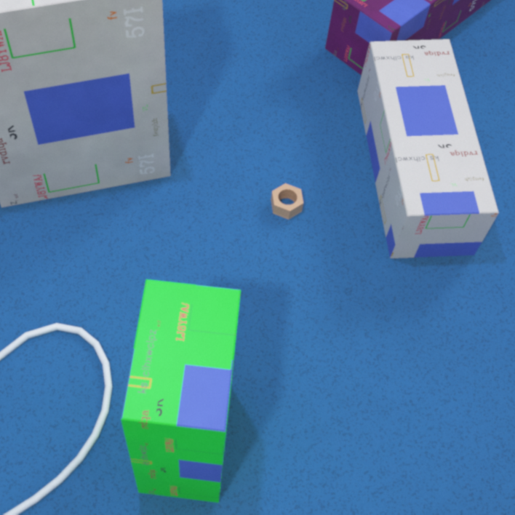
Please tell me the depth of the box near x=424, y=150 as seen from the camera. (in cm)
approx. 66.3 cm

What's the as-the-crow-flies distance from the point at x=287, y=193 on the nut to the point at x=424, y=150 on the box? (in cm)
approx. 12.3 cm

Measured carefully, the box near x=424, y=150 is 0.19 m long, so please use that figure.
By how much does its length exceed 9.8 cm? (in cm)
9.2 cm

